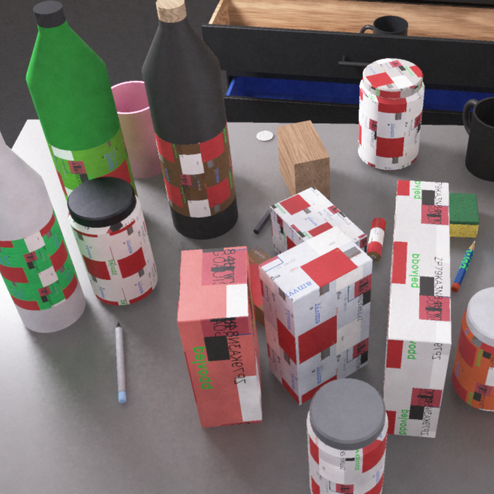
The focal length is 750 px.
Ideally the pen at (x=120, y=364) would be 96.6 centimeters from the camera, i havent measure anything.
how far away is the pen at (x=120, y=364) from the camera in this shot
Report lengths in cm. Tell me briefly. Estimated at 83.9 cm.
